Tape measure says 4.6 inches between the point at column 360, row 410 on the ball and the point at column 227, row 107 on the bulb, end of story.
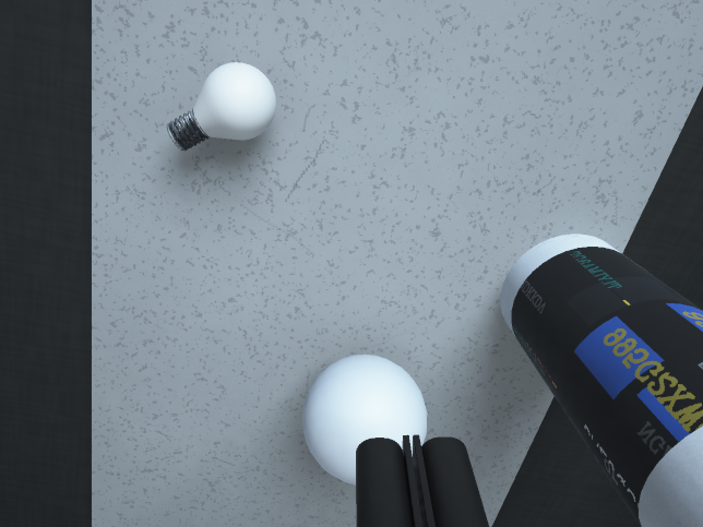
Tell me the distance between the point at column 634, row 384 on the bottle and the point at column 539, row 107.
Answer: 4.1 inches.
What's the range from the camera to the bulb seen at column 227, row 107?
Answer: 6.1 inches.
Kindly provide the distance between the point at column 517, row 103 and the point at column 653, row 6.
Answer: 2.1 inches.
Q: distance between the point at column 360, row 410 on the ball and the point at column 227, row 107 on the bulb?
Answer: 4.6 inches.
